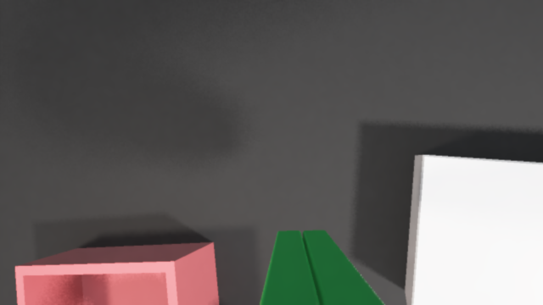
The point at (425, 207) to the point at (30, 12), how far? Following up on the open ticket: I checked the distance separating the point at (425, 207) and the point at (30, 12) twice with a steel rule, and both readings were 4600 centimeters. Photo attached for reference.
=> It looks closer to 30.9 centimeters, so I'd double-check that 4600 centimeters.
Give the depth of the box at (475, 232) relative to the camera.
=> 16.2 centimeters
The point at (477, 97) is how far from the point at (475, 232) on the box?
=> 8.1 centimeters
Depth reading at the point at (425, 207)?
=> 16.8 centimeters
